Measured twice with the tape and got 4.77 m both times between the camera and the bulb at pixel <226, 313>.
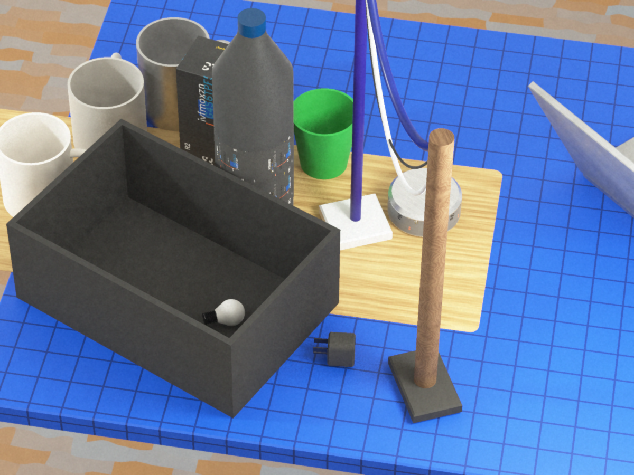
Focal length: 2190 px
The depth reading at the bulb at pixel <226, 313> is 4.77 m.
